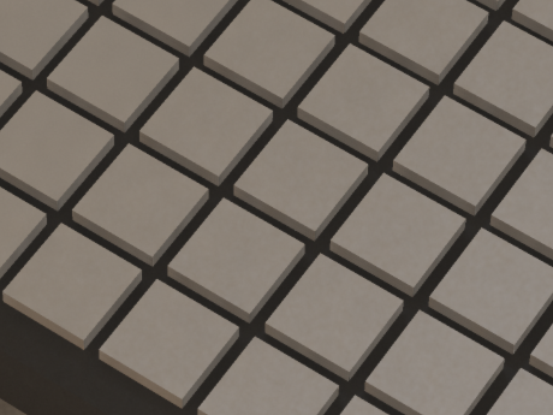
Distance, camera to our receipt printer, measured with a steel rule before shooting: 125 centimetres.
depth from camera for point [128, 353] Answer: 50.4 centimetres.
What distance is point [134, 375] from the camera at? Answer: 50.4 centimetres.
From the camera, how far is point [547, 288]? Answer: 51.2 centimetres.
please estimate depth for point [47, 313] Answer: 50.8 centimetres.
